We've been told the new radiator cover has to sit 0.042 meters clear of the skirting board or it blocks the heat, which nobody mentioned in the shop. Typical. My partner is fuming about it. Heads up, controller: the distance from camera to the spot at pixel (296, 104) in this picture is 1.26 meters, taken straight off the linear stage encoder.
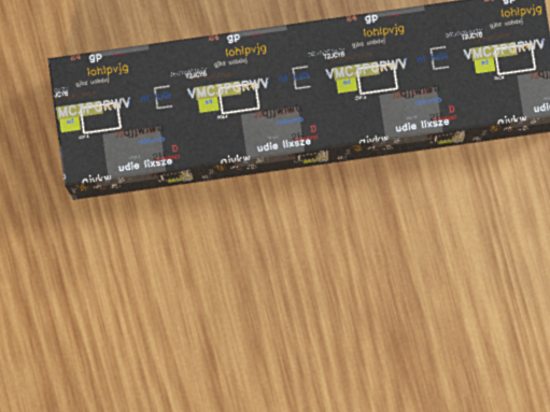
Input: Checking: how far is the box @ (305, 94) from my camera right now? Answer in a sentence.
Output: The camera is 1.26 meters from the box @ (305, 94).
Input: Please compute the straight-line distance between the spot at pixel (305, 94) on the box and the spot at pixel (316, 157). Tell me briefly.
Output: Straight line: 0.03 meters.
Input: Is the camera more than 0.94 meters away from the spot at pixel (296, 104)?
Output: Yep
